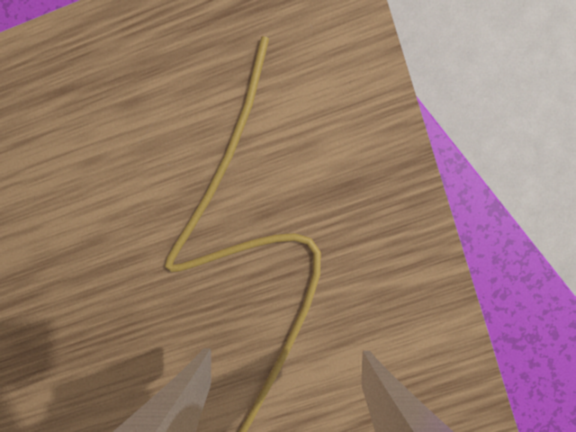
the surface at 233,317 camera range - 22 centimetres
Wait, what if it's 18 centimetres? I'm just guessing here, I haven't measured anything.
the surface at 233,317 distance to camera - 22 centimetres
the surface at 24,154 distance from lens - 21.2 centimetres
